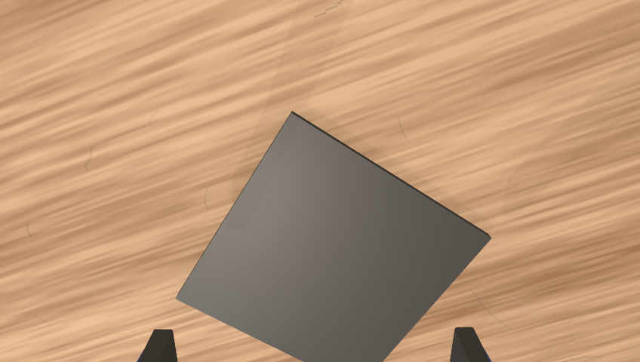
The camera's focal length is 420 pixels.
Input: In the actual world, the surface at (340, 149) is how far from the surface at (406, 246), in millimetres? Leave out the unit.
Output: 48
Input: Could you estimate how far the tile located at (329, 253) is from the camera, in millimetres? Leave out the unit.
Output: 168
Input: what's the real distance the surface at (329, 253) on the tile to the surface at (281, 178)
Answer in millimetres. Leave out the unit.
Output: 36
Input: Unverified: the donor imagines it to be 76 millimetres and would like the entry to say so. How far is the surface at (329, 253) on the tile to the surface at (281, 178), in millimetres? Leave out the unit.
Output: 36
